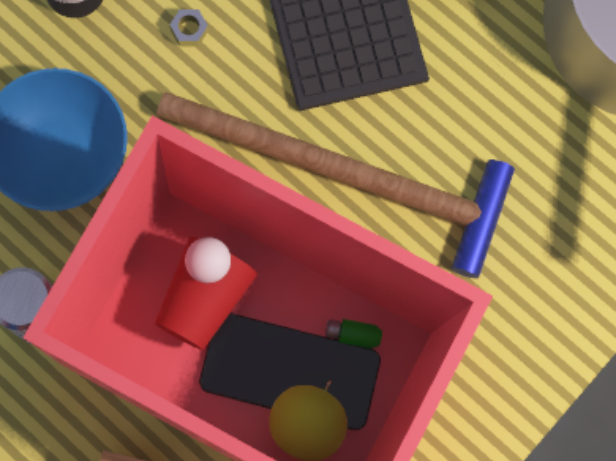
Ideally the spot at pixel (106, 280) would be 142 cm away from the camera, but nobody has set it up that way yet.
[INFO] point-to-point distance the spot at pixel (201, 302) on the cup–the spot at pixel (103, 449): 16.8 cm.
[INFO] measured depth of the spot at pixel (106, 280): 114.6 cm.
